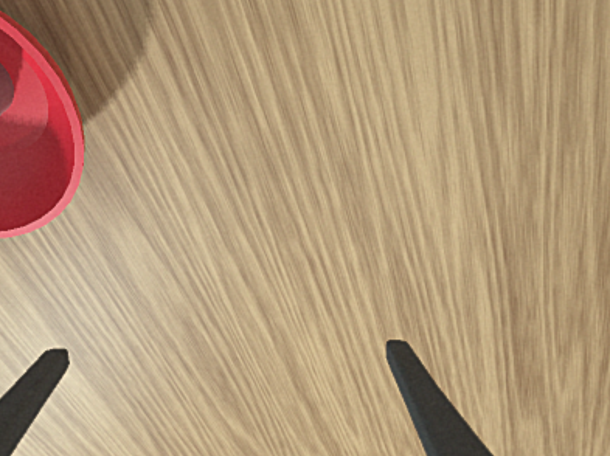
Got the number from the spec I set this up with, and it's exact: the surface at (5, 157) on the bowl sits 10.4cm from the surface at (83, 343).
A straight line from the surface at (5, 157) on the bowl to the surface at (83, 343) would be 10.4cm long.
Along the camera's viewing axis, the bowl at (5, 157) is 17.5cm out.
